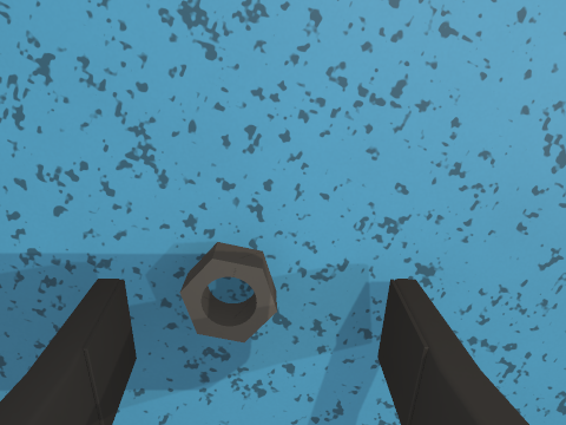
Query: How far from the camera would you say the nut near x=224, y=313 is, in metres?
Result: ~0.099 m
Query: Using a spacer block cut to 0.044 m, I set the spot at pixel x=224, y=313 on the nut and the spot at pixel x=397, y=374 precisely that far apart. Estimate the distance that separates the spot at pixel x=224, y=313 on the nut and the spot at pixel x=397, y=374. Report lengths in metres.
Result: 0.044 m
